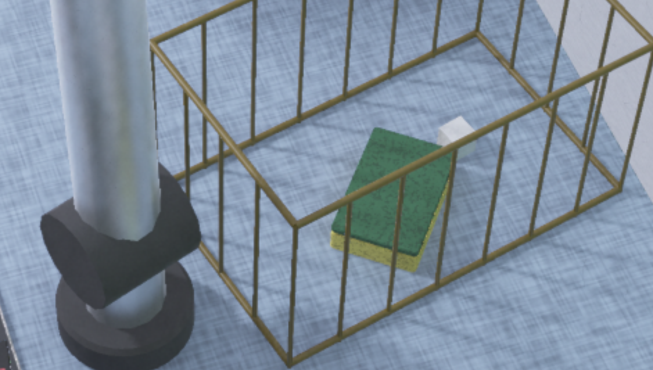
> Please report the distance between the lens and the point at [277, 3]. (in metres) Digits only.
1.86
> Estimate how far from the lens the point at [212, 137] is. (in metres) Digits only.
1.76
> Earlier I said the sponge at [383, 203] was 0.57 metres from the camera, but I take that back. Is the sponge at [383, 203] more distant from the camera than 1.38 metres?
Yes.
